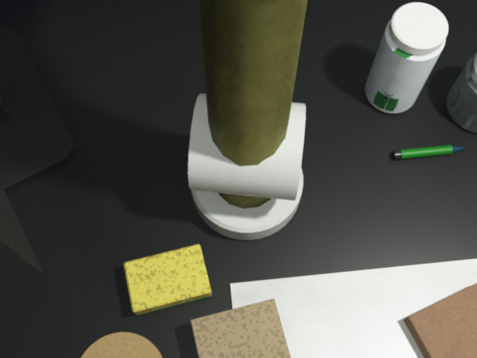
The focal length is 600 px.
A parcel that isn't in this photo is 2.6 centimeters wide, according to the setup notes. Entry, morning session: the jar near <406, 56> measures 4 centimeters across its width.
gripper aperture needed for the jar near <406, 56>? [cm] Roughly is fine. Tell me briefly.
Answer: Using the given value, 4 centimeters.
